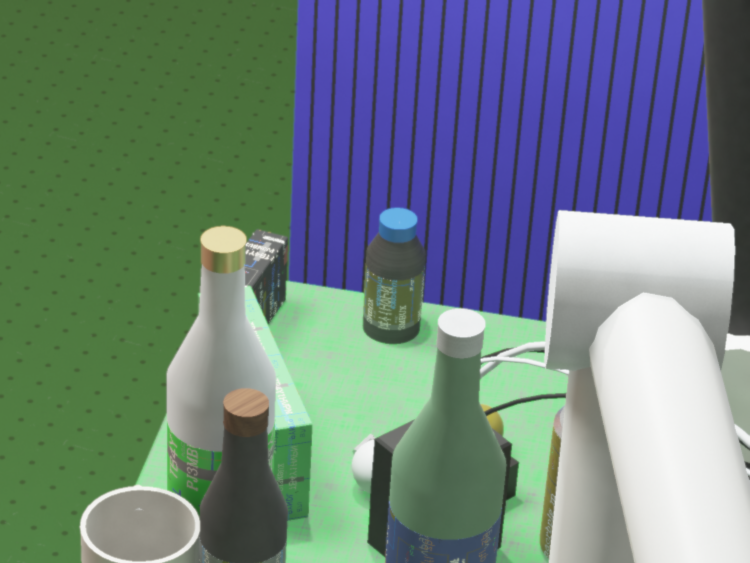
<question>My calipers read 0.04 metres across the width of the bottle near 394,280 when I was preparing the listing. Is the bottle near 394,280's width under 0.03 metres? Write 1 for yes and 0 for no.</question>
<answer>0</answer>
